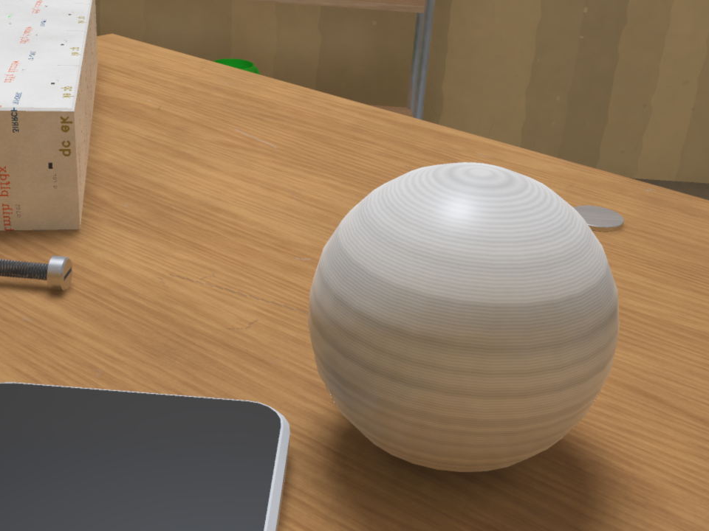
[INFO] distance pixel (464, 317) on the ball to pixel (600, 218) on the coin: 0.186 m
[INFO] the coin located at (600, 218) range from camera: 0.348 m
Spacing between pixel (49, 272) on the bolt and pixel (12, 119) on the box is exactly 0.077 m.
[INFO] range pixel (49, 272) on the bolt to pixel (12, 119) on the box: 0.077 m
